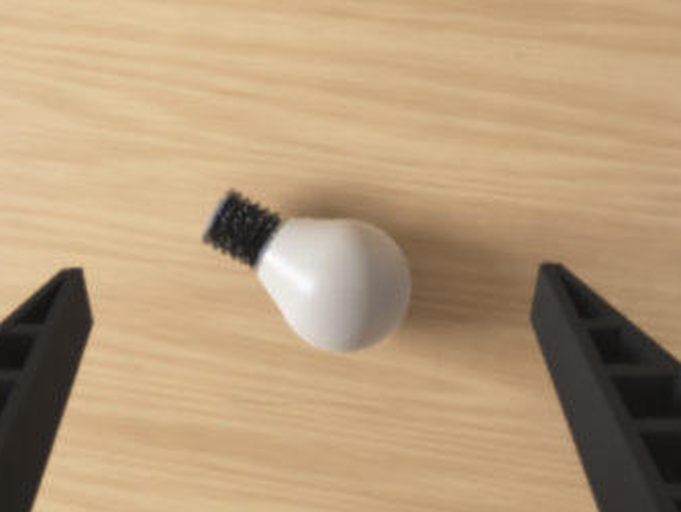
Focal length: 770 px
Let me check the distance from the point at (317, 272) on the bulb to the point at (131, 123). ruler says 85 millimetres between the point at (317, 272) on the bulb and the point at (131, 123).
85 millimetres
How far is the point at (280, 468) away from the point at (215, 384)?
35 millimetres
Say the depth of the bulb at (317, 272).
207 millimetres
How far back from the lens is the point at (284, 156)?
239 millimetres
